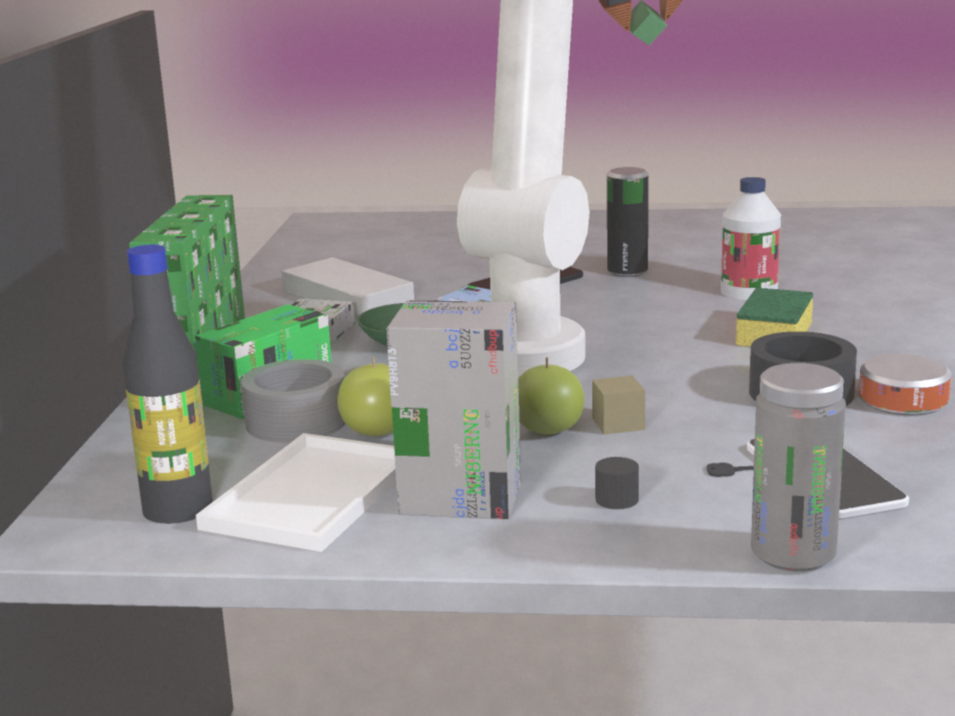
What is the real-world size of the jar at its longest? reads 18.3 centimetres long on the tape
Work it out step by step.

Physical span = 18.3 cm, as given
Answer: 18.3 cm
